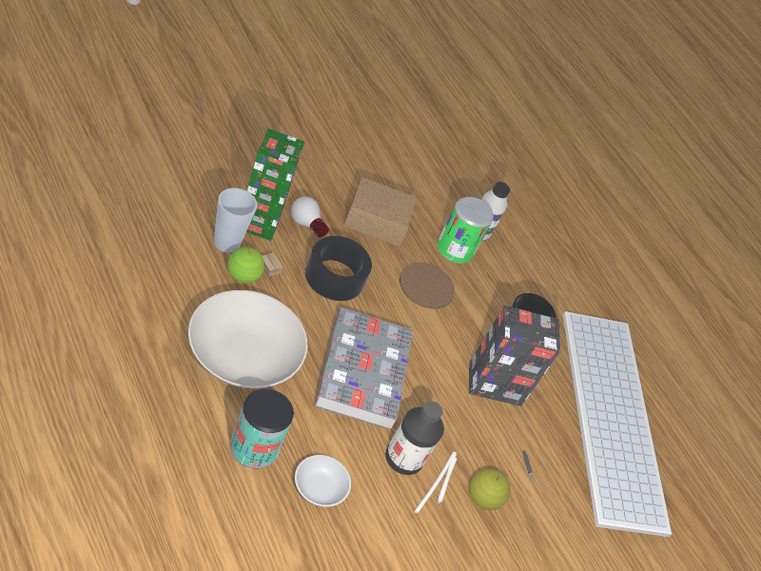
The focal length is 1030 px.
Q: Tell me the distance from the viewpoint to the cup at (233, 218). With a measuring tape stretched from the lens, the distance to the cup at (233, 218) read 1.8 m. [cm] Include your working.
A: Depth ≈ 180.0 cm, as given
Answer: 180.0 cm
